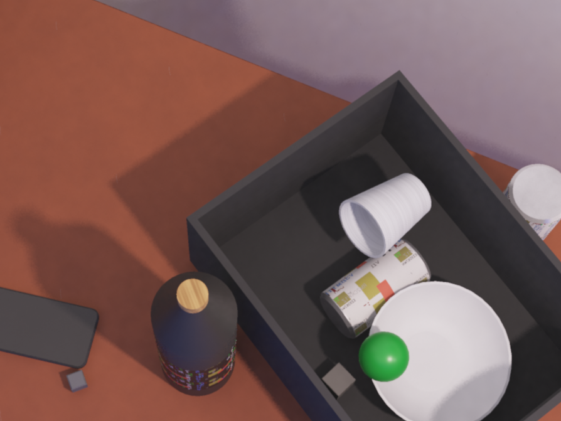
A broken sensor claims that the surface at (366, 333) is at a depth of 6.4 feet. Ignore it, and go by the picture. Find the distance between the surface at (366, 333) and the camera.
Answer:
about 5 feet
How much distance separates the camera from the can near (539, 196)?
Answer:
about 4.8 feet
